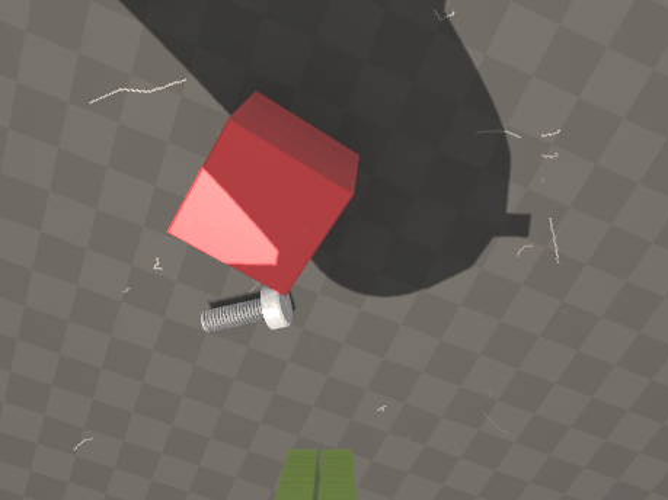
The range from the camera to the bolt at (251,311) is 0.27 metres.
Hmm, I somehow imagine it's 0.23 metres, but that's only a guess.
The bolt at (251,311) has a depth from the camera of 0.27 metres.
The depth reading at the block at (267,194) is 0.21 metres.
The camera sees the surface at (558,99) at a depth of 0.23 metres.
